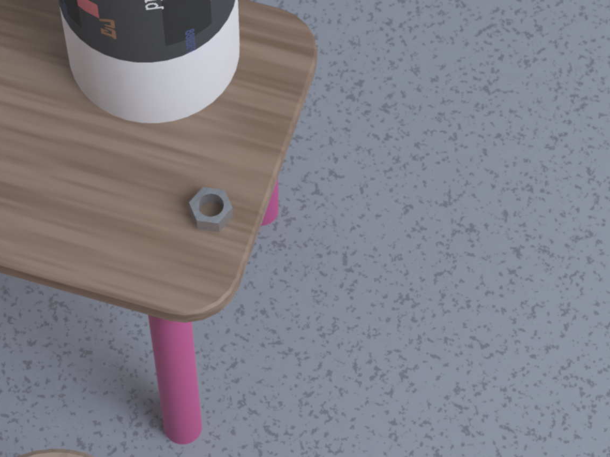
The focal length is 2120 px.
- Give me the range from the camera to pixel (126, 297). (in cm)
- I'd say 70 cm.
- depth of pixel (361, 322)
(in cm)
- The camera is 84.6 cm from pixel (361, 322).
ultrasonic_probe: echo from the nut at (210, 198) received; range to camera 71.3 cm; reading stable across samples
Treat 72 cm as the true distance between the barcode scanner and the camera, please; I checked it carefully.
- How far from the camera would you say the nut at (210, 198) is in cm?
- 71.3 cm from the camera.
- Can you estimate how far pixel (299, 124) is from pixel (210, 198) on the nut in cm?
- Straight line: 18 cm.
